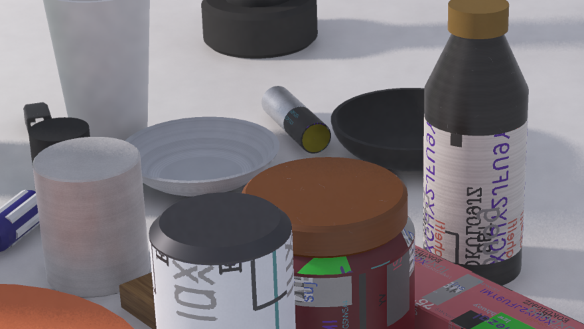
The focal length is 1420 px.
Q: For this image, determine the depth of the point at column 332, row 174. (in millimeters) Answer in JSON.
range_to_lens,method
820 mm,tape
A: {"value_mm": 820}
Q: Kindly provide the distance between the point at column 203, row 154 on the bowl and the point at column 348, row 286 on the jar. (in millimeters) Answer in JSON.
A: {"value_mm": 413}
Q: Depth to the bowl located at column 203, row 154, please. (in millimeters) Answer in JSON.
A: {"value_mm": 1164}
